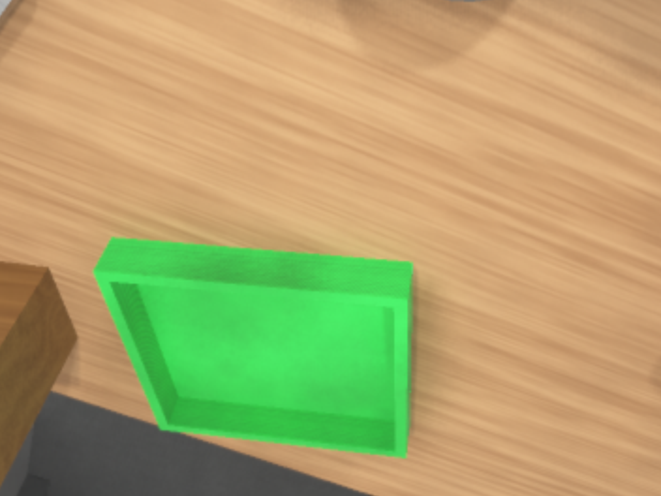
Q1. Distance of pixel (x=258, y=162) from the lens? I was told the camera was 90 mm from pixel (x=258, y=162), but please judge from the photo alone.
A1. The camera is separated from pixel (x=258, y=162) by 305 mm.

